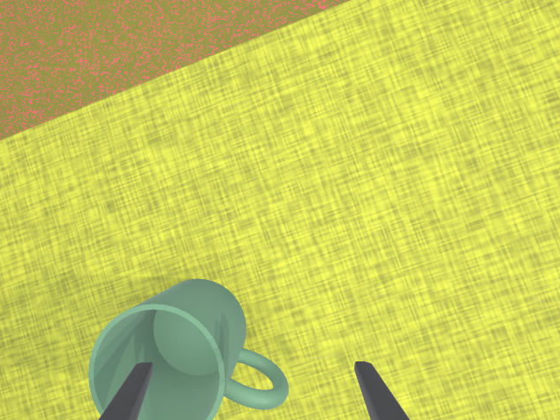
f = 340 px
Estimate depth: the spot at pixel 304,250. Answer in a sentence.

Seen from the camera, the spot at pixel 304,250 lies at a depth of 262mm.

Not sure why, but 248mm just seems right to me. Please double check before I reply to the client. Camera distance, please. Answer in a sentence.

The spot at pixel 304,250 has a depth from the camera of 262mm.

